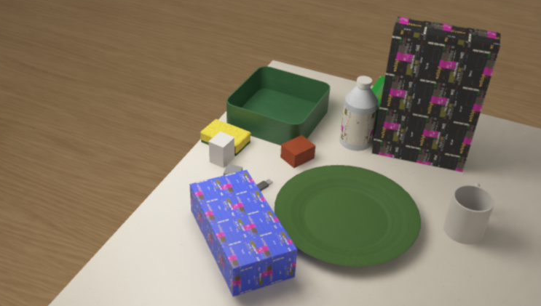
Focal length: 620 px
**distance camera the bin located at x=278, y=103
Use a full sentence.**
Seen from the camera, the bin located at x=278, y=103 lies at a depth of 145 centimeters.

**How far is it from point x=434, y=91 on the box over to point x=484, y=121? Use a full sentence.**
A straight line from point x=434, y=91 on the box to point x=484, y=121 would be 30 centimeters long.

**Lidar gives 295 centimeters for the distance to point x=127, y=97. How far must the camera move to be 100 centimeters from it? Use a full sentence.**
That would be 195 centimeters.

